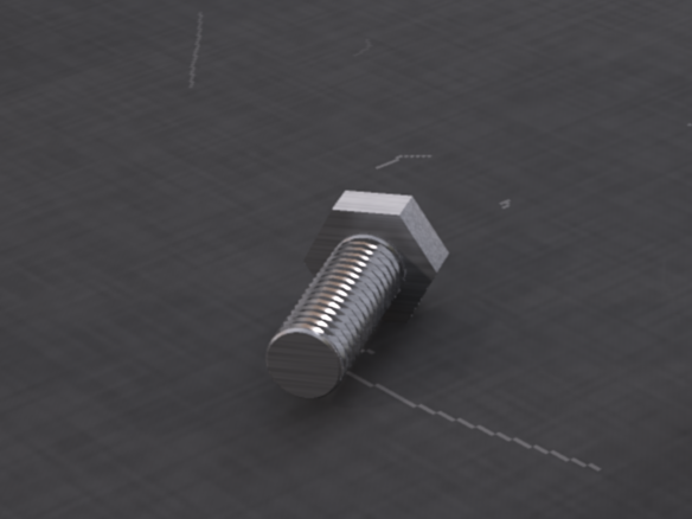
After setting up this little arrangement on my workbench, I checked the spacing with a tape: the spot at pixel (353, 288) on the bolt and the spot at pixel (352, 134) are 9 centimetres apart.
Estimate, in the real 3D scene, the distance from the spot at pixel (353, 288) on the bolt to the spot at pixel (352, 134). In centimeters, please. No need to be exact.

9 centimetres

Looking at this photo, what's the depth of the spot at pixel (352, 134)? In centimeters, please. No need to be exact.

50 centimetres

